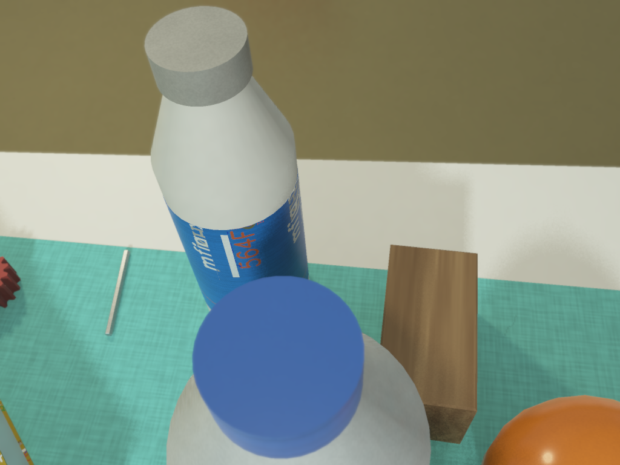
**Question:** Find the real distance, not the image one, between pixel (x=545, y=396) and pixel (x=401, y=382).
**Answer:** around 14.9 centimetres

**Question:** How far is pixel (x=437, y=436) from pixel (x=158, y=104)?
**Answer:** around 129.6 centimetres

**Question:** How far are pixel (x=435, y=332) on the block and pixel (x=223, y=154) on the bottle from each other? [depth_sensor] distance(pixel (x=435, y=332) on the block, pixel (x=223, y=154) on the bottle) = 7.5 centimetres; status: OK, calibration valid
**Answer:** 7.5 centimetres

